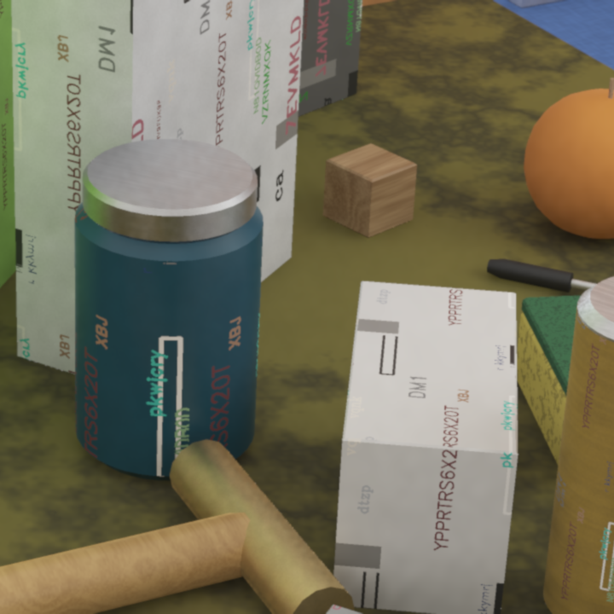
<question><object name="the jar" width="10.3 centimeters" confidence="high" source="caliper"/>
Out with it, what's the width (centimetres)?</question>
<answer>10.3 centimeters</answer>
